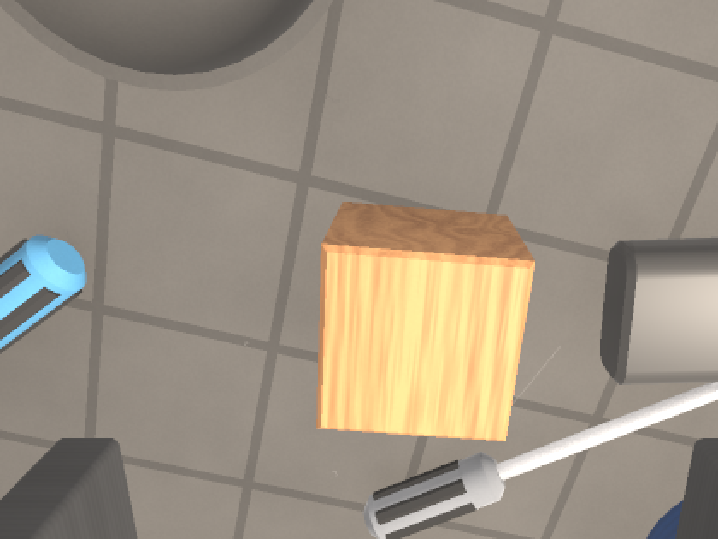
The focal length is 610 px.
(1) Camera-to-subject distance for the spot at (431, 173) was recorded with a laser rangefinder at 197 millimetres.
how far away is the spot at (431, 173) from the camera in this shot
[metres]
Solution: 0.197 meters.
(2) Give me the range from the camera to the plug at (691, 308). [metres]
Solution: Approx. 0.178 meters.
